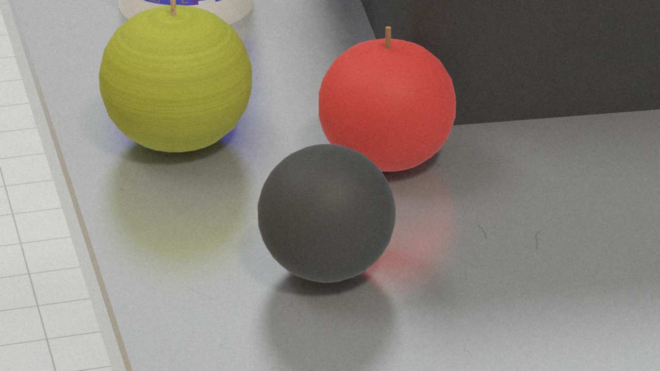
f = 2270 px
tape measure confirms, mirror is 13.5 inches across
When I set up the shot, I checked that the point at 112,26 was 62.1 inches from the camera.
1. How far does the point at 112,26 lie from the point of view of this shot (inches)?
62.1 inches
